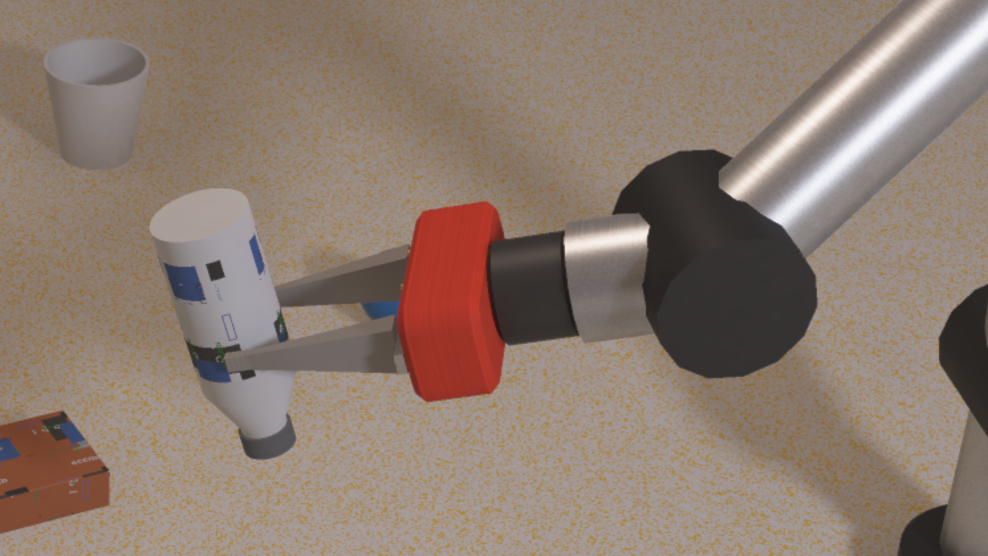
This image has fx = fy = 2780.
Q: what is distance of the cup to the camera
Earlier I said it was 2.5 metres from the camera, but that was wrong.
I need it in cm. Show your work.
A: Real span ≈ 10.3 cm
Edge pixels: (96, 37), (96, 169)
Apparent span = 169 − 37 = 132 px
Distance from the camera = focal length × real span / apparent span = 2780 × 10.3 / 132 = 216.9 cm
